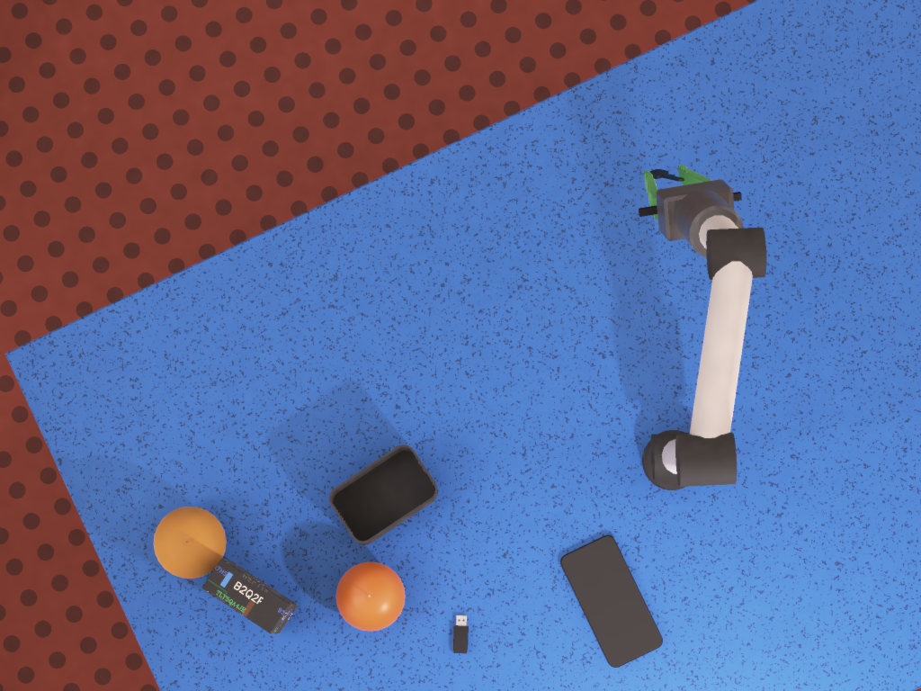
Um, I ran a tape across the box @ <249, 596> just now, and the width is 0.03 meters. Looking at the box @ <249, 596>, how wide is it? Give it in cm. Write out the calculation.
Physical size ≈ 3.0 cm (given)
No estimate is needed, so the answer is 3.0 cm.
